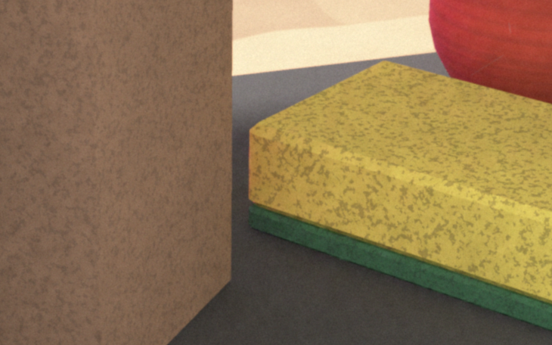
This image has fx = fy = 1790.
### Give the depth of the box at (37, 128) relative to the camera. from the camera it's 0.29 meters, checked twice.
Using the given value, 0.29 meters.

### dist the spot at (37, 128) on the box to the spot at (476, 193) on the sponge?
It comes to 0.09 meters.

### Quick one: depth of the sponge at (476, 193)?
It's 0.337 meters away.

